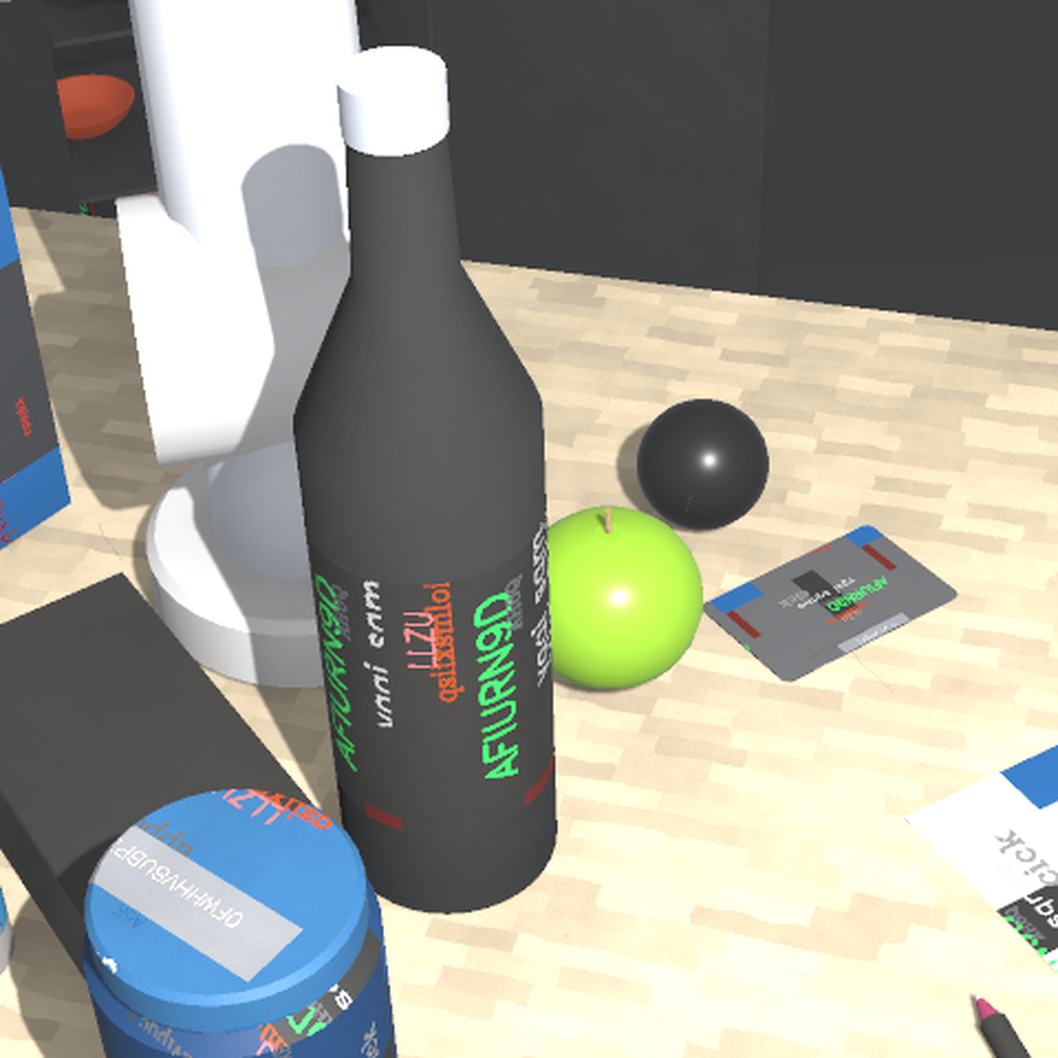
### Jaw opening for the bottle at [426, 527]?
7.3 cm

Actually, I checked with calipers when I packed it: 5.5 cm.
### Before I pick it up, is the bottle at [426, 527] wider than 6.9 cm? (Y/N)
N

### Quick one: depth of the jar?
44.3 cm

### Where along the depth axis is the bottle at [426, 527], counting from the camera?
49 cm

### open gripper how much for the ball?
3.9 cm

